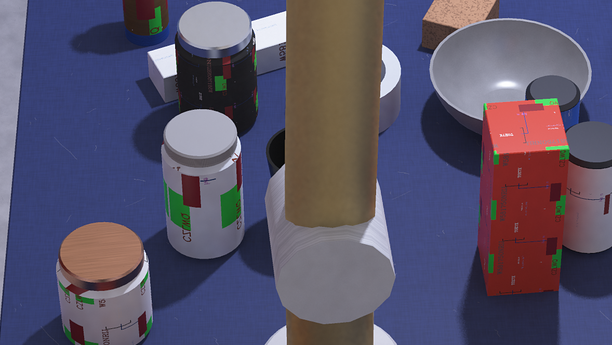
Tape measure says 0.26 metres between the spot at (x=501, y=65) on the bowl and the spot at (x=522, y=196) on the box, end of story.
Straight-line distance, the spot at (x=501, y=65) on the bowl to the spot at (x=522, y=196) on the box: 0.26 metres.
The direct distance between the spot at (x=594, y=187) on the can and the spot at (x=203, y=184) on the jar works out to 0.29 metres.
